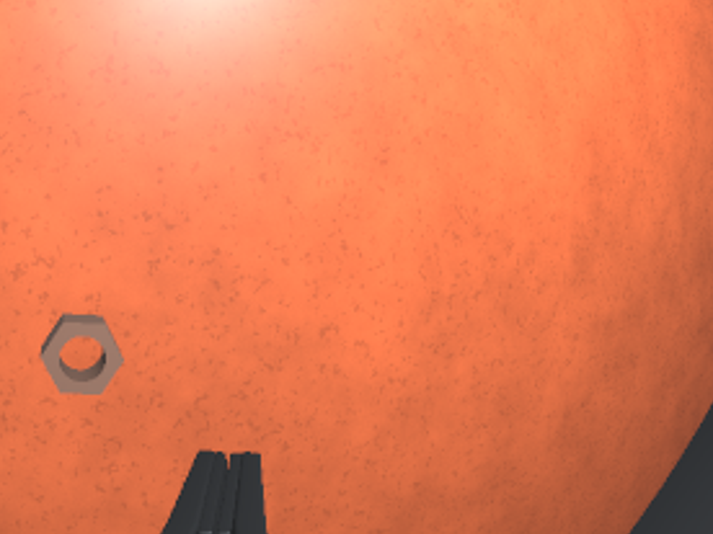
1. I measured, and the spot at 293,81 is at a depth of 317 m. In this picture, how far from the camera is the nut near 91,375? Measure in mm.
268 mm
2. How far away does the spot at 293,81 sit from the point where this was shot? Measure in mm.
Roughly 317 mm. The 317 m figure must have the wrong number or unit.
